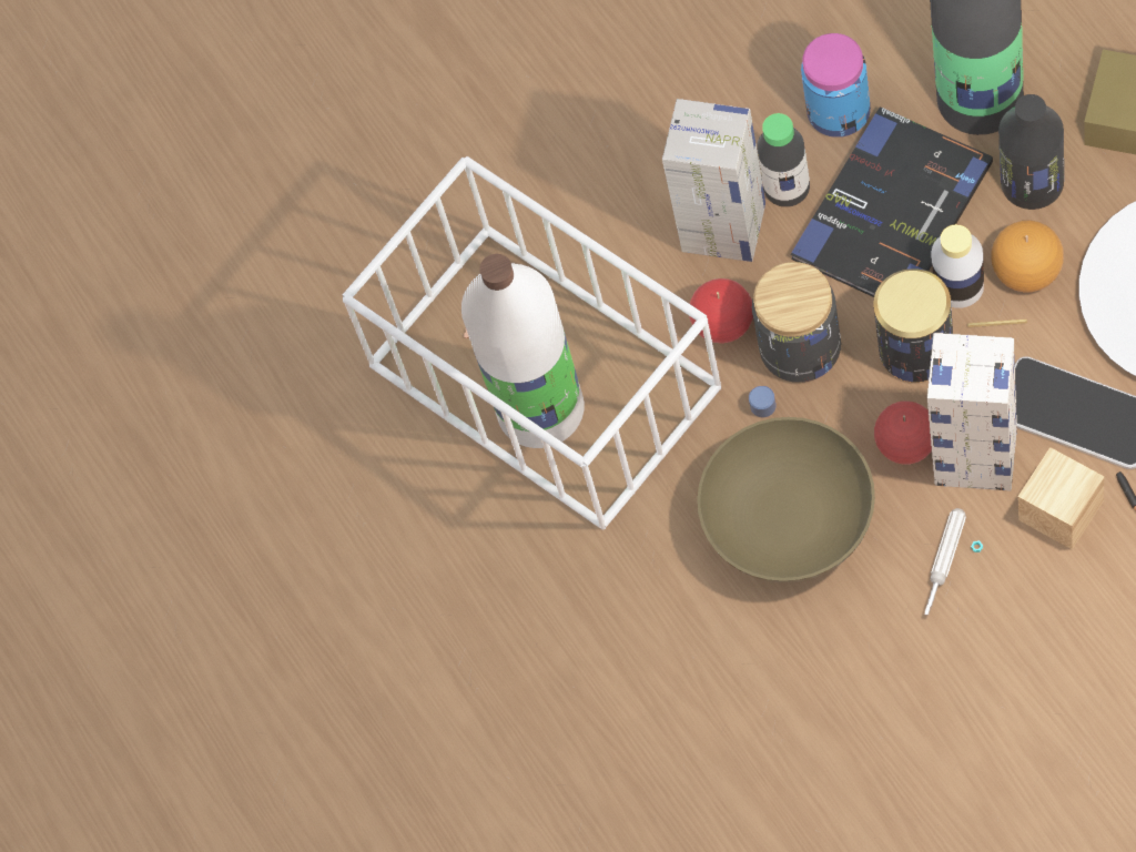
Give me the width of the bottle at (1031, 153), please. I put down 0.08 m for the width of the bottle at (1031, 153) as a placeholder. About 0.06 m.
